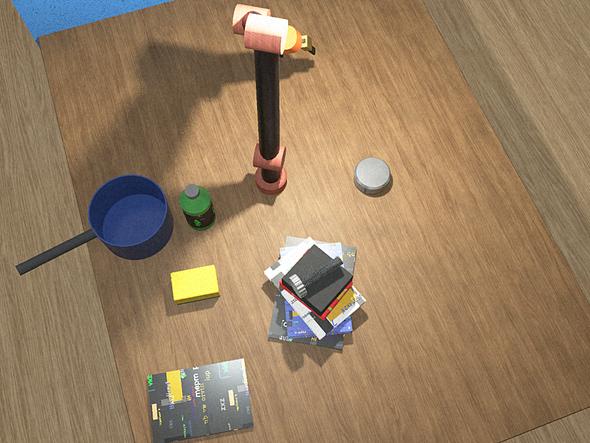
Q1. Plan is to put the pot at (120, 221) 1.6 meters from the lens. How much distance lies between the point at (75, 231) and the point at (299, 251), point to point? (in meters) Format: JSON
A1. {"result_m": 1.33}

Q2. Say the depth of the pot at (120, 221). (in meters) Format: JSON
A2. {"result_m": 1.409}

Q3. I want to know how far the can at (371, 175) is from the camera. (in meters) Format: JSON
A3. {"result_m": 1.422}

